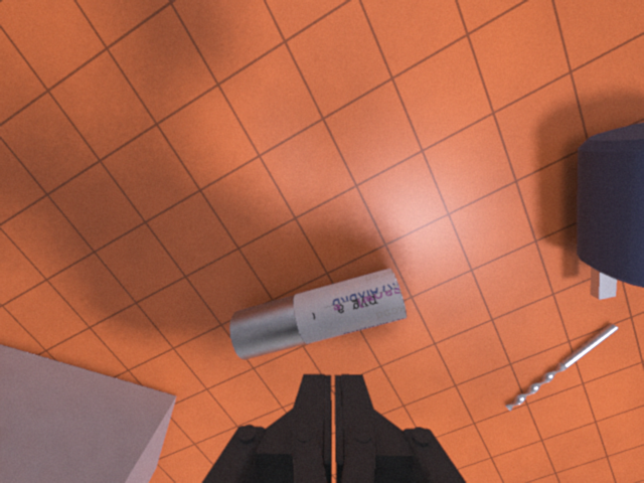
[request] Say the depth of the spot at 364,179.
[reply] 115 millimetres.
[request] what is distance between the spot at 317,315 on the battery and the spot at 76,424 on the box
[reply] 113 millimetres.
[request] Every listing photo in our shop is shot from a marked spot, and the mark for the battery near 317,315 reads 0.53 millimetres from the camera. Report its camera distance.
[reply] I think there's been a mix-up: it looks like 112 millimetres, not 0.53 millimetres.
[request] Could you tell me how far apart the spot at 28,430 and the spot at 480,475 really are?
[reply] 221 millimetres.
